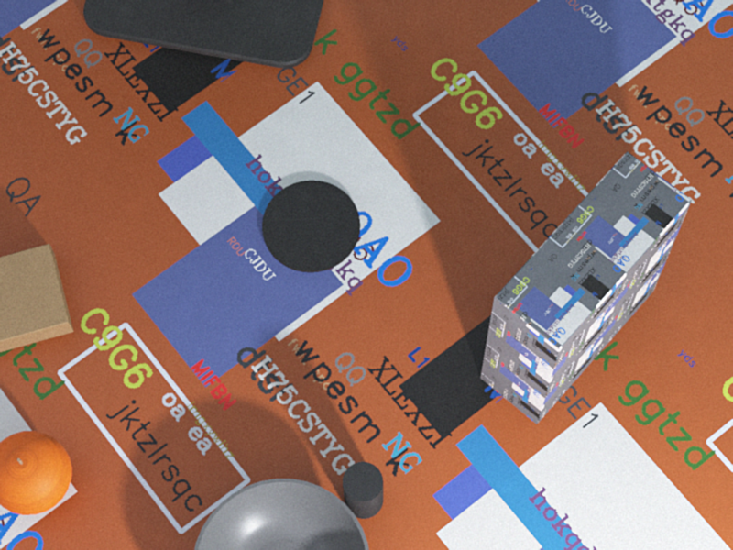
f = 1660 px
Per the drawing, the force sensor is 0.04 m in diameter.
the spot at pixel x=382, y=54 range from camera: 1.55 m
